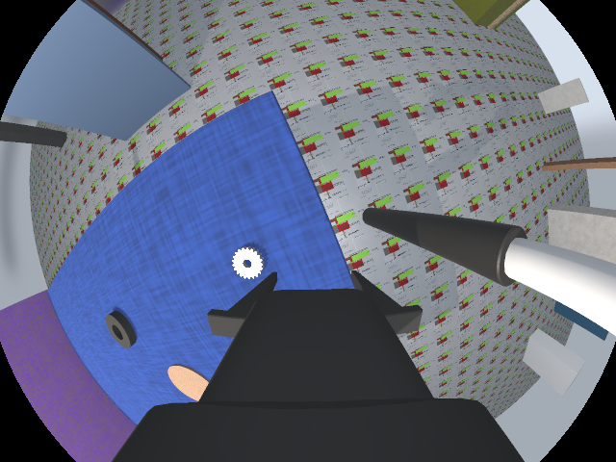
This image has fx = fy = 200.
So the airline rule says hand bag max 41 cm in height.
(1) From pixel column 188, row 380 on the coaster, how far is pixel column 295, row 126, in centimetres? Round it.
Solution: 106 cm
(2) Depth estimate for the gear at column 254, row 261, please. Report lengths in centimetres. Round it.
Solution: 20 cm
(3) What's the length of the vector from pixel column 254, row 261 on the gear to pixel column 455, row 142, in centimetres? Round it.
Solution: 130 cm
